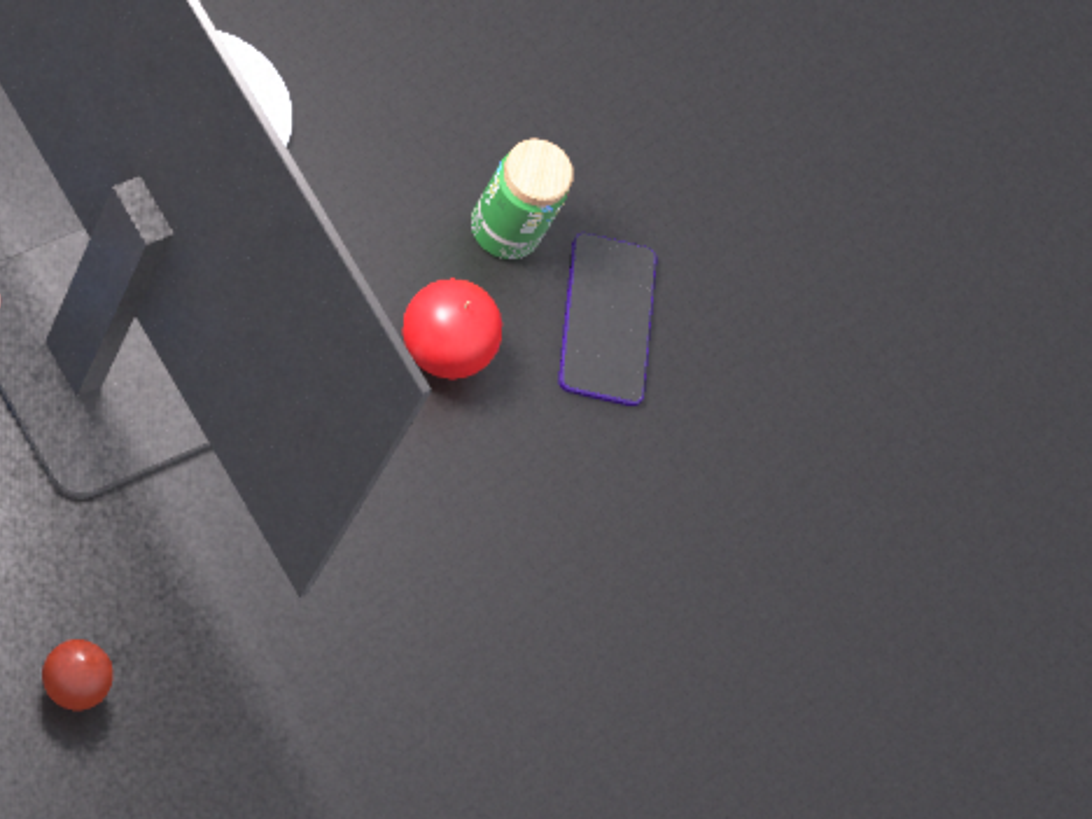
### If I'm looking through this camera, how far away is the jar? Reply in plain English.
Close to 3.98 m.

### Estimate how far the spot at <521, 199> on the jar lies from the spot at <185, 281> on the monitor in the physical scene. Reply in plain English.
That's roughly 0.41 m.

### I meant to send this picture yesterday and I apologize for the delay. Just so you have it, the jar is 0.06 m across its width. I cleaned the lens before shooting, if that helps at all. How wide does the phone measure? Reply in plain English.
0.07 m

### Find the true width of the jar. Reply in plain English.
Using the given value, 0.06 m.

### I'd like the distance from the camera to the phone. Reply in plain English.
3.97 m.

